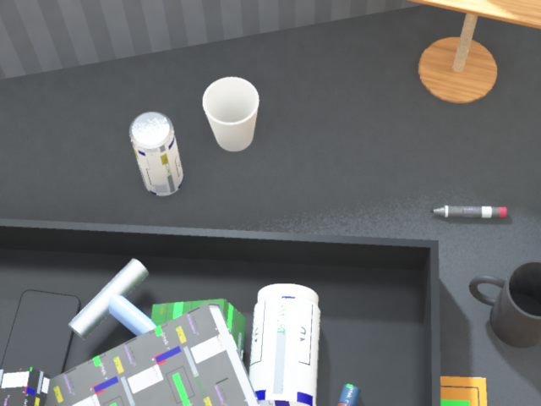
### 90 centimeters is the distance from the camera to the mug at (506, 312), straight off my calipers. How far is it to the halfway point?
45 centimeters

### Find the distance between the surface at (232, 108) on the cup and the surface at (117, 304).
26.2 centimeters

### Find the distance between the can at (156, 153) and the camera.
94.6 centimeters

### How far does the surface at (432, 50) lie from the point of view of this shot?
110 centimeters

